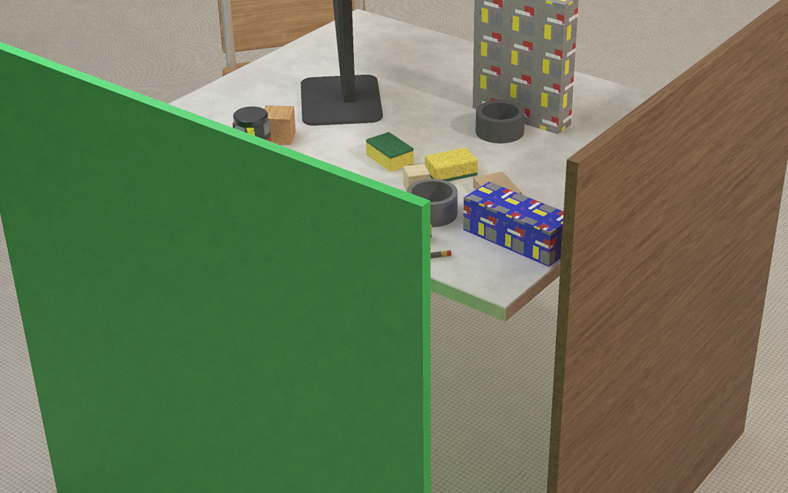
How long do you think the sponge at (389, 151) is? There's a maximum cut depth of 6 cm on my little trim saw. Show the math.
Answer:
Depth ≈ 262.6 cm
Opposite edges: (369, 138), (409, 165)
Apparent size = √((409 − 369)² + (165 − 138)²) = 48 px
Focal length ≈ 1330 px
Physical size = depth × apparent size ÷ focal length = 262.6 × 48 ÷ 1330 = 9.5 cm
